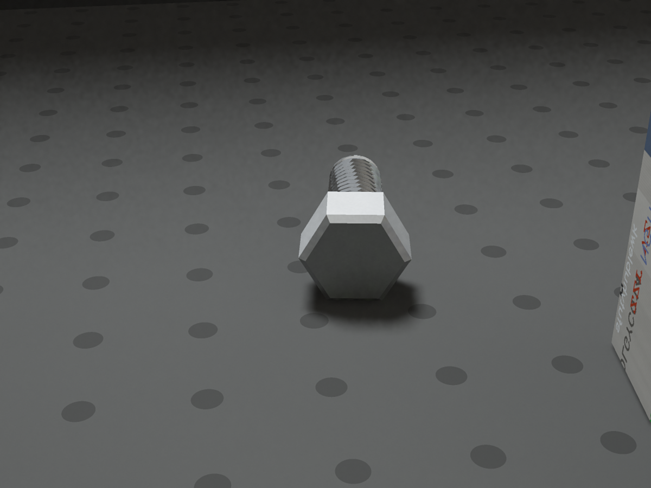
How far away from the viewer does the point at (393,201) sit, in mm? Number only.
293
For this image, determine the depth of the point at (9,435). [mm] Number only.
193
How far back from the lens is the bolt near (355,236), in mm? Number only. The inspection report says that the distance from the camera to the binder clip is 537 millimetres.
229
